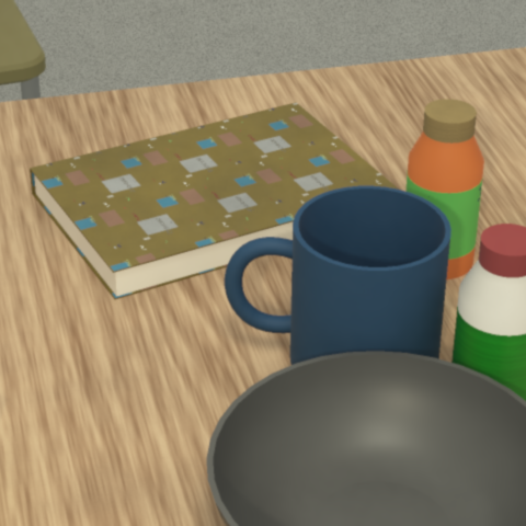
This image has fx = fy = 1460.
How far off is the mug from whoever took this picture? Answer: 74.5 centimetres
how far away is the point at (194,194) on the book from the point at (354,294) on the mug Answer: 21 centimetres
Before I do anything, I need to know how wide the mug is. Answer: 12 centimetres
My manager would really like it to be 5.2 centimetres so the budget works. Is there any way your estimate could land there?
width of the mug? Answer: 12 centimetres
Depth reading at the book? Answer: 92.4 centimetres
